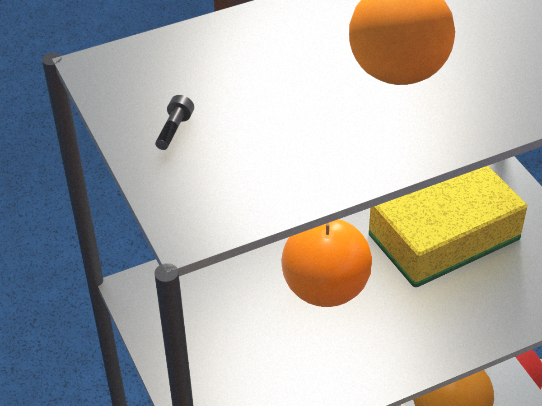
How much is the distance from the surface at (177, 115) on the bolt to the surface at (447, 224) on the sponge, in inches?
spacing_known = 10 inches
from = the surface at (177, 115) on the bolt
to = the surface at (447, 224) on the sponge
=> 10 inches
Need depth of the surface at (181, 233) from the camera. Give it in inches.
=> 21.8 inches
